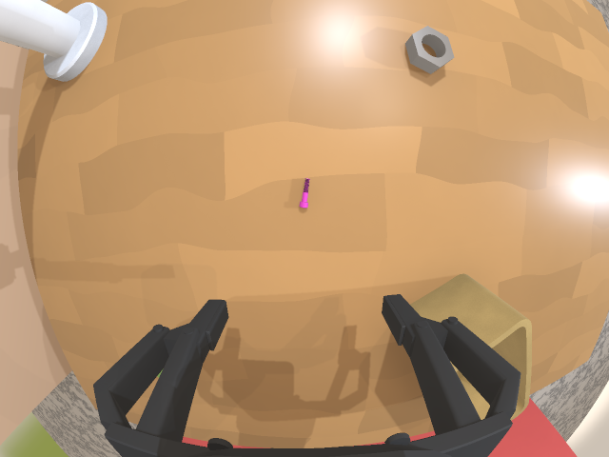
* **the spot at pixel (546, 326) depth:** 21.4 cm.
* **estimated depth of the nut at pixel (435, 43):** 15.2 cm.
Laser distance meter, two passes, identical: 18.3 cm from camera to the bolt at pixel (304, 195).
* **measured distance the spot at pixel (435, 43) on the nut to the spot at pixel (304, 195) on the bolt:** 16.3 cm.
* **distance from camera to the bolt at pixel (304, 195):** 18.3 cm.
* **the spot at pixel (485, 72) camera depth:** 16.3 cm.
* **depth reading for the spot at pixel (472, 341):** 8 cm.
